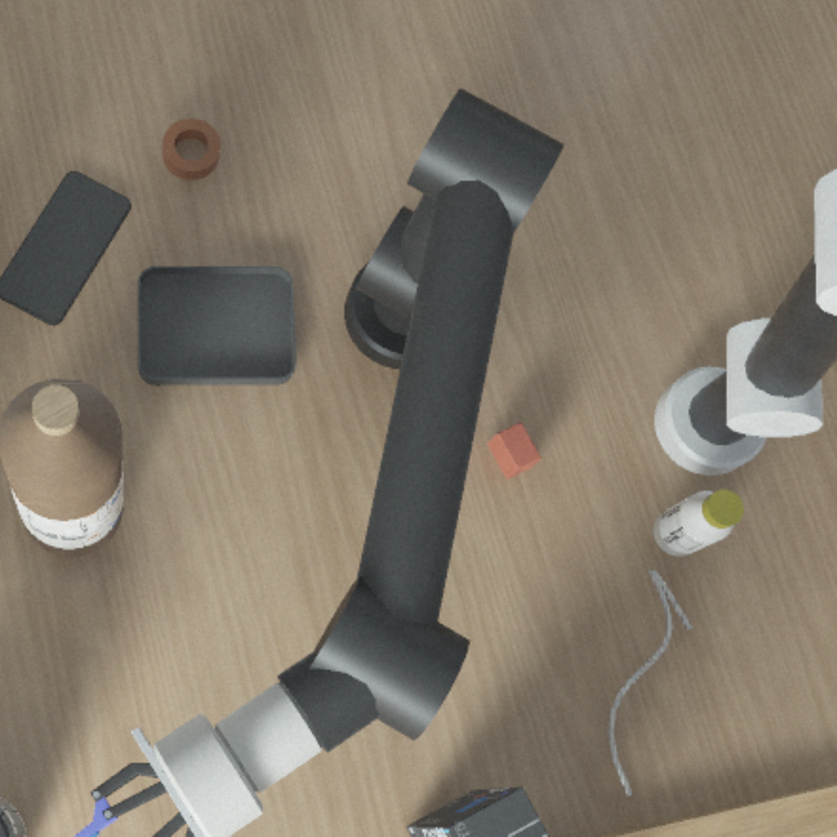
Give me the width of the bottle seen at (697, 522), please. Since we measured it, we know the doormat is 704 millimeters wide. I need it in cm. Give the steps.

Distance from the camera ≈ 117.0 cm
Edge pixels: (687, 498), (709, 542)
Size in the image = √((709 − 687)² + (542 − 498)²) = 49 px
Focal length ≈ 1410 px
True size = distance from the camera × size in the image / focal length = 117.0 × 49 / 1410 = 4.1 cm
